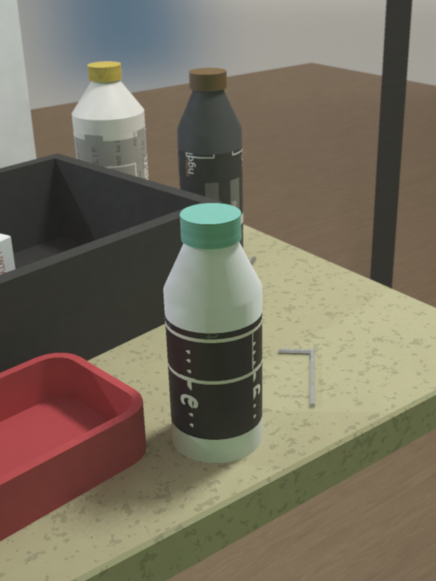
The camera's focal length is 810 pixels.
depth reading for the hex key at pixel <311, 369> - 51.1cm
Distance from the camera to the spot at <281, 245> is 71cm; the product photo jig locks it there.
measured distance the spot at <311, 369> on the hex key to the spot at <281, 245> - 21.6cm
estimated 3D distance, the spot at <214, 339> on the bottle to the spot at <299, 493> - 10.5cm
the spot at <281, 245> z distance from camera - 71cm
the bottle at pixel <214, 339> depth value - 40.3cm
